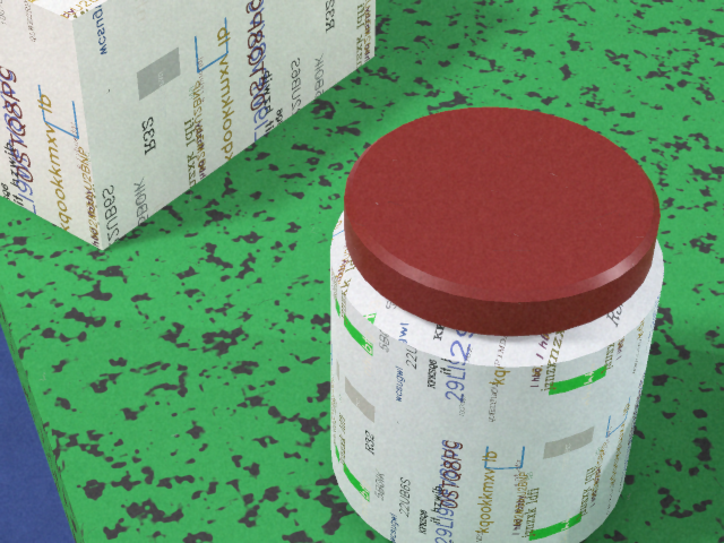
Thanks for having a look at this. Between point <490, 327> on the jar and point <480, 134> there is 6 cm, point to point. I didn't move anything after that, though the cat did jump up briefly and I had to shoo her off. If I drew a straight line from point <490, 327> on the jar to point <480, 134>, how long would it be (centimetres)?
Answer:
6 cm
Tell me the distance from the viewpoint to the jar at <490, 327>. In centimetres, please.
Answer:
31.6 cm
